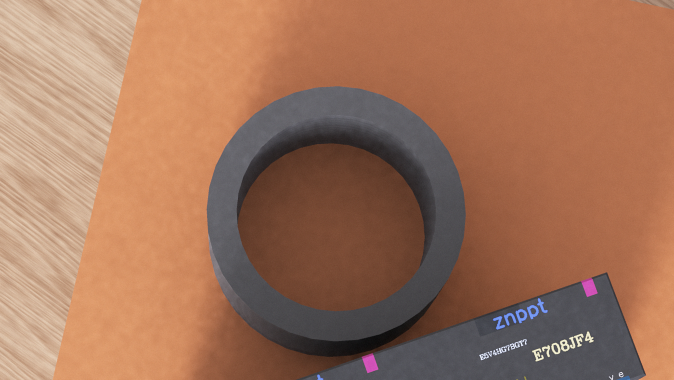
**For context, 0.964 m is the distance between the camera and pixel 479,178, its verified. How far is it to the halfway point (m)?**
0.482 m

